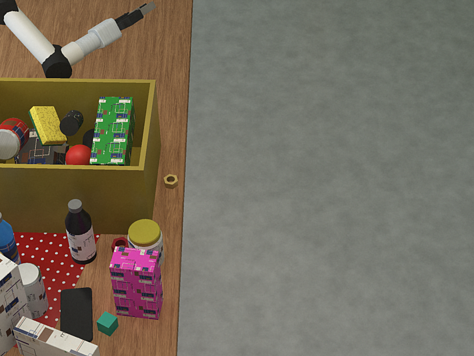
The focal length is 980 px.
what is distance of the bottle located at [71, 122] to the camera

About 7.4 ft

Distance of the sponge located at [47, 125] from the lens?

About 7.4 ft

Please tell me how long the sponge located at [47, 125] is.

About 0.3 ft

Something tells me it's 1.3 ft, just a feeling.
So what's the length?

About 0.3 ft

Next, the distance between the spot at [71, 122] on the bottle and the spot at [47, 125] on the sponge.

About 0.2 ft

